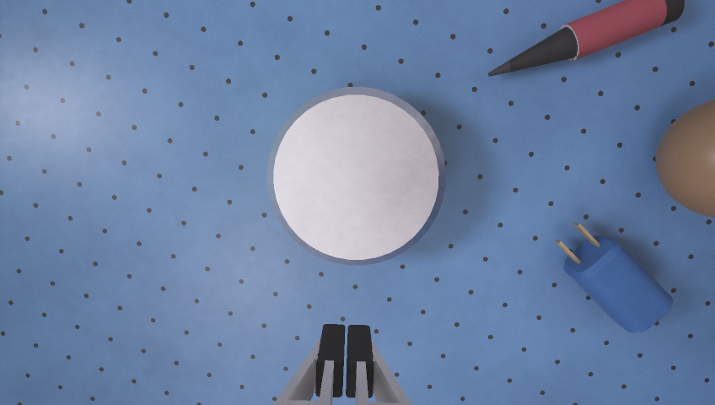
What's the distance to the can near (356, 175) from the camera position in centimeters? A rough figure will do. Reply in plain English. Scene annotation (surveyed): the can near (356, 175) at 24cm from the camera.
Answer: The depth is 24cm.
